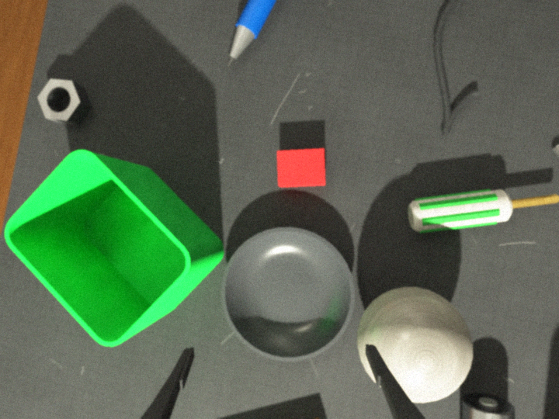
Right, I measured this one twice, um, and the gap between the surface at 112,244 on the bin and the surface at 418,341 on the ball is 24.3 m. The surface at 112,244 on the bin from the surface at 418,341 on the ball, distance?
24.3 m can't be right. It looks like about 24.3 cm.
